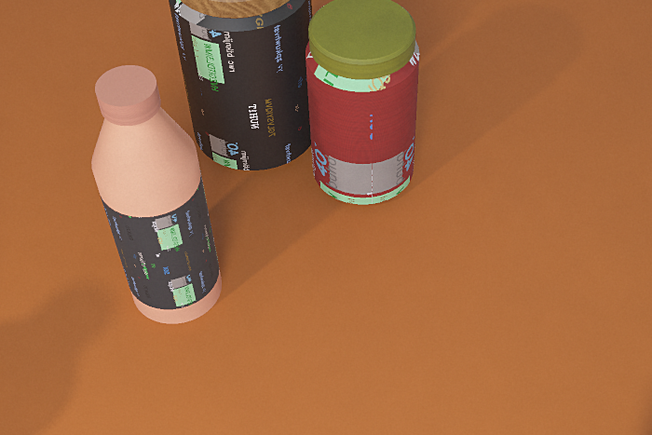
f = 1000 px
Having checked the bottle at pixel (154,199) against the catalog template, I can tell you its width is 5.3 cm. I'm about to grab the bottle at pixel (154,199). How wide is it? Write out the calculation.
Actual size = 5.3 cm (given)
No estimate is needed, so the answer is 5.3 cm.
